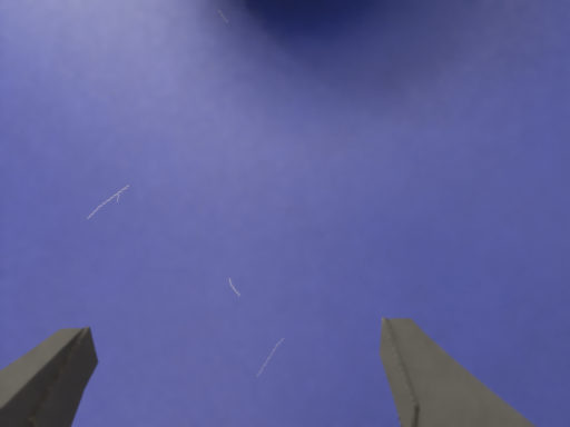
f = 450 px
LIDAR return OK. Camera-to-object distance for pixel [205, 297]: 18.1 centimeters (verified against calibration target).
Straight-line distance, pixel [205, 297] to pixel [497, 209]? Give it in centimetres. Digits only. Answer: 11.4
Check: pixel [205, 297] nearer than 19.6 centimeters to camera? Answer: Yes
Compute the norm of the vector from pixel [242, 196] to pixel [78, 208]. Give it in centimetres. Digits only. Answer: 8.2
